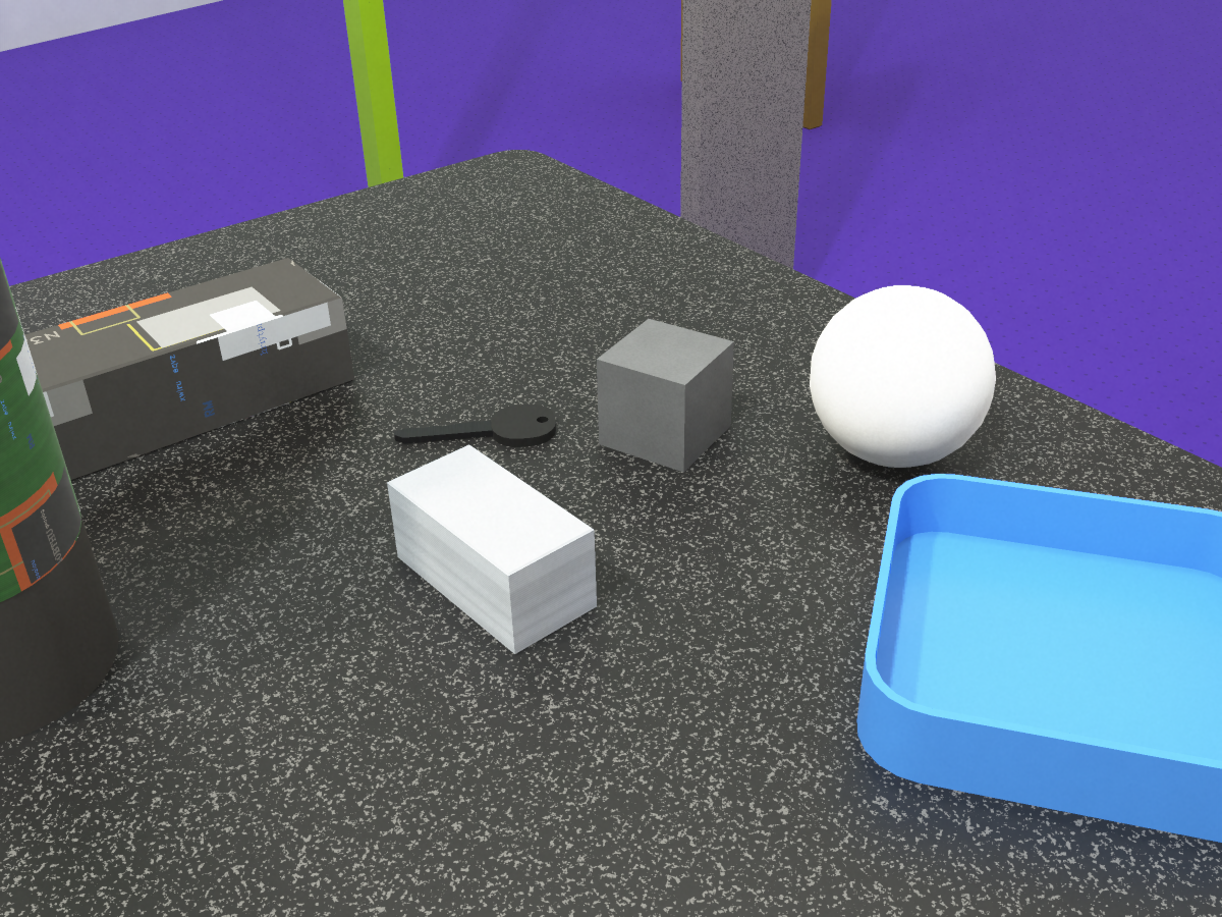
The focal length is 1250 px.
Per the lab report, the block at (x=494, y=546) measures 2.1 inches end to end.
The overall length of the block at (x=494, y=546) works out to 2.1 inches.
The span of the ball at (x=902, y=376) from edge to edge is 1.8 inches.
